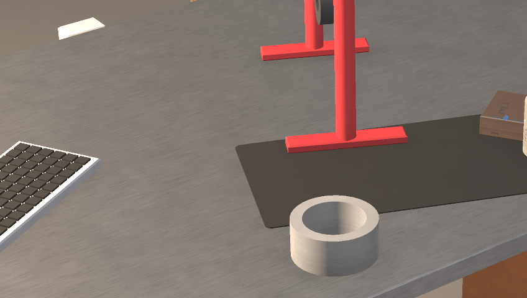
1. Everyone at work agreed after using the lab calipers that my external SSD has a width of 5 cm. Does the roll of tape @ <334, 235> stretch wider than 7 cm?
yes
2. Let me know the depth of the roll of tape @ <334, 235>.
182 cm
